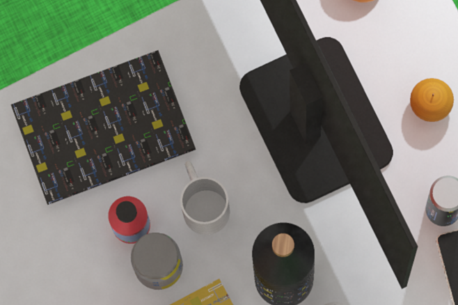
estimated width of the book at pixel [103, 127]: 0.16 m
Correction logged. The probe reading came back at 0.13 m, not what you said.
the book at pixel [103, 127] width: 0.13 m
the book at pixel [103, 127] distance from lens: 3.11 m
